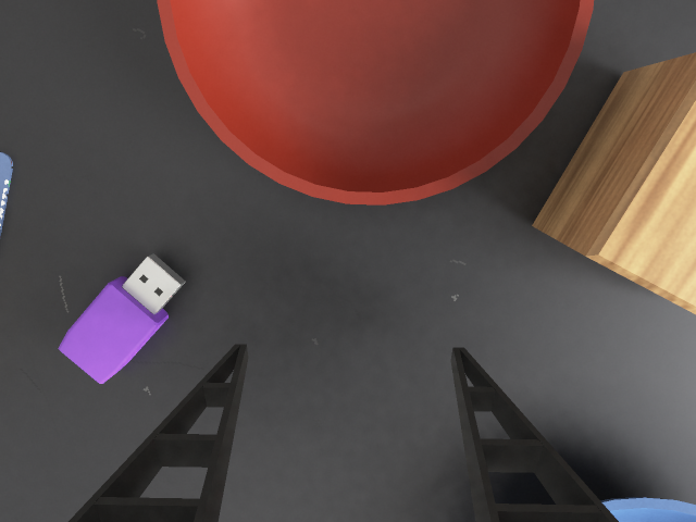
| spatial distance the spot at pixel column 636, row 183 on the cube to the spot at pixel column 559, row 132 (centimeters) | 4 |
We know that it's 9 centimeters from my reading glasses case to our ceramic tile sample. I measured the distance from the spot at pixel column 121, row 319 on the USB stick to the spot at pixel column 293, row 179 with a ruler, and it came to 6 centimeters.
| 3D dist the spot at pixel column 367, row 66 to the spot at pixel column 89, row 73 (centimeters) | 7 |
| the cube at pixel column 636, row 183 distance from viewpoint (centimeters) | 10 |
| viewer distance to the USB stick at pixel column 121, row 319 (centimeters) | 15 |
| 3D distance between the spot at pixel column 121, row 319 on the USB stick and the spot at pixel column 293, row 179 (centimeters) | 6 |
